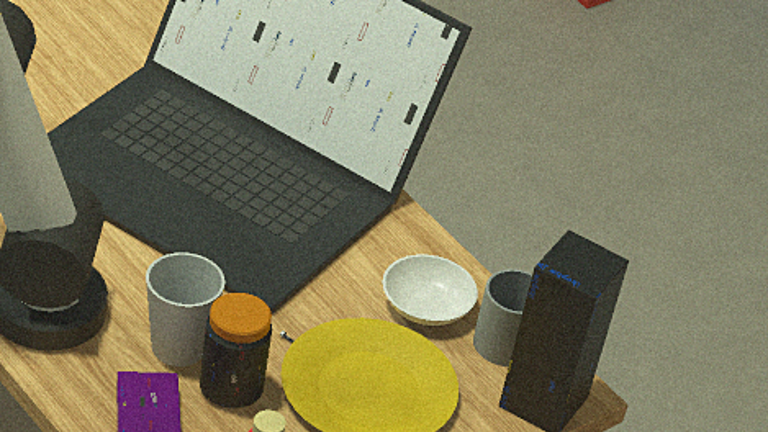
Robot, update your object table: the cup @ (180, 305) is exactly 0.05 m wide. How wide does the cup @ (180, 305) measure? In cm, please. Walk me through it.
Real size = 5.0 cm (from the question)
There's nothing to calculate: the width is 5.0 cm.
